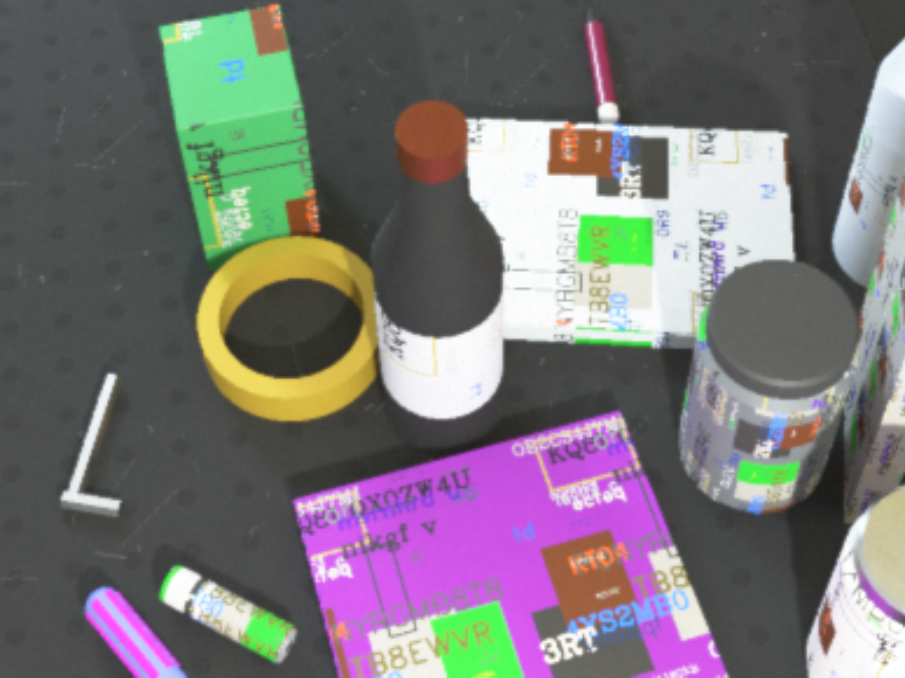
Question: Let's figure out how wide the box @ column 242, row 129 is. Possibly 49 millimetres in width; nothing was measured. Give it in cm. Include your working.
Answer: Depth ≈ 86.7 cm
Edge pixels: (183, 149), (304, 125)
Apparent size = √((304 − 183)² + (149 − 125)²) = 123 px
Focal length ≈ 1750 px
Real size = depth × apparent size ÷ focal length = 86.7 × 123 ÷ 1750 = 6.1 cm
